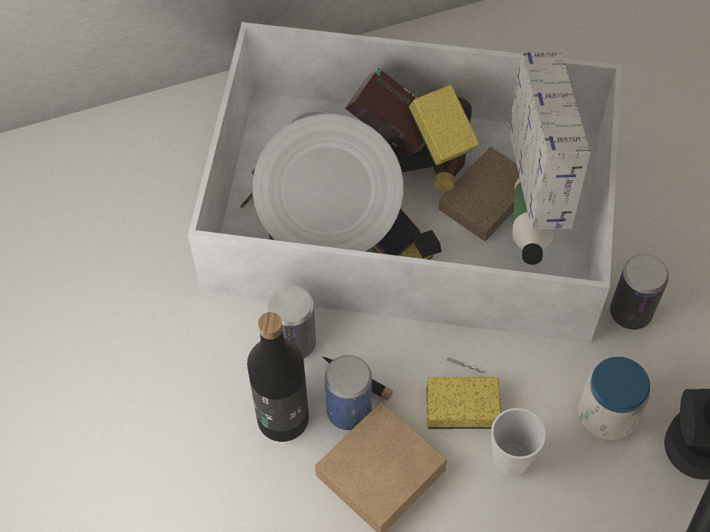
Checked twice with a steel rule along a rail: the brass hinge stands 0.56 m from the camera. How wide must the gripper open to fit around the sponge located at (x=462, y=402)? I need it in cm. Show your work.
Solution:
Distance: about 182.2 cm
Edge pixels: (463, 377), (463, 428)
Apparent size = 428 - 377 = 51 px
Focal length: about 1260 px
Real size = distance * apparent size / focal length = 182.2 * 51 / 1260 = 7.4 cm
